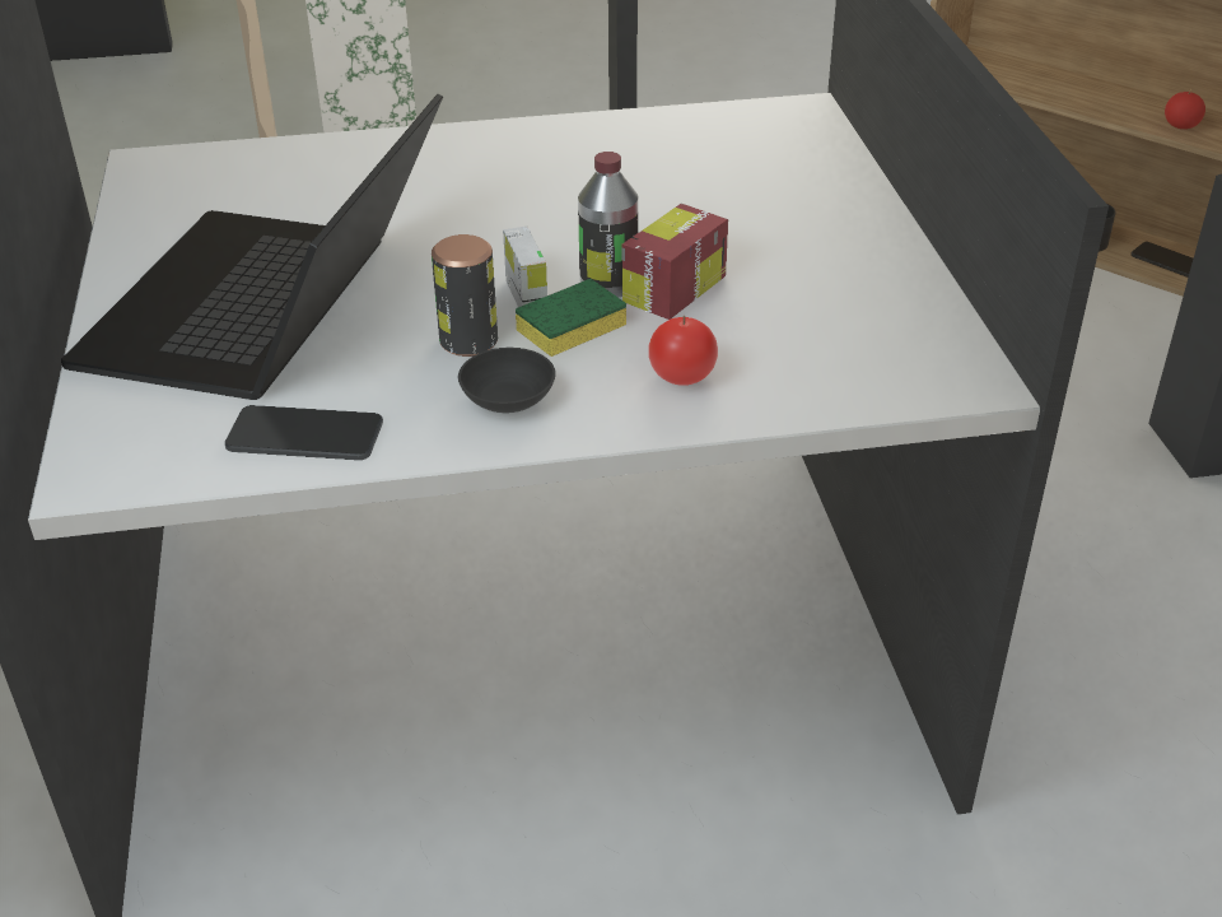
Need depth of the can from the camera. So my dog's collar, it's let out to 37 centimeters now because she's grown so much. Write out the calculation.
Physical size ≈ 13.3 cm
Edge pixels: (460, 234), (468, 355)
Apparent size = sqrt((468 - 460)^2 + (355 - 234)^2) = 121 px
Focal length ≈ 1480 px
Distance from the camera = focal length * physical size / apparent size = 1480 * 13.3 / 121 = 162.7 cm
